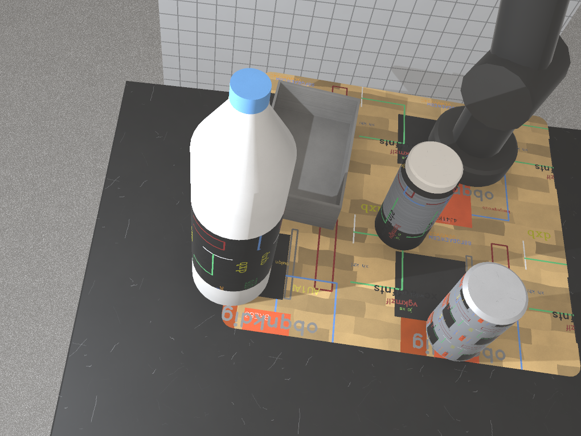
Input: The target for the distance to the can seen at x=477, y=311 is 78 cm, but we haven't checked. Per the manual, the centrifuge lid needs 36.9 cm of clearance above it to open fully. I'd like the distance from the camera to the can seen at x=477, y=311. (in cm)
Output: Around 59.8 cm.
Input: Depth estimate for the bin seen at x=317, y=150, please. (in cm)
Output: Around 81.6 cm.
